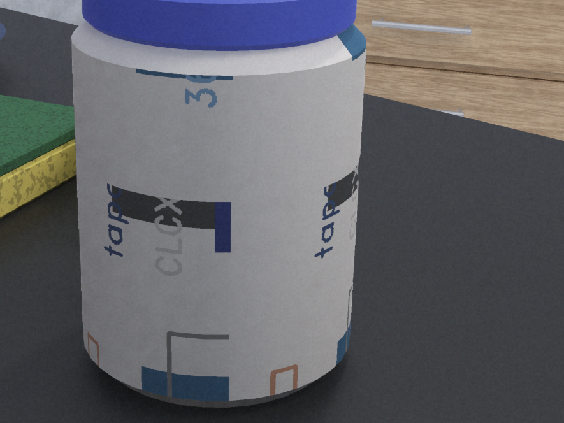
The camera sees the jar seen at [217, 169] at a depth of 12 inches.
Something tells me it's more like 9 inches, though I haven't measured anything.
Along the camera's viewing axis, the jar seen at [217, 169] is 12 inches out.
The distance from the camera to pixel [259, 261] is 13 inches.
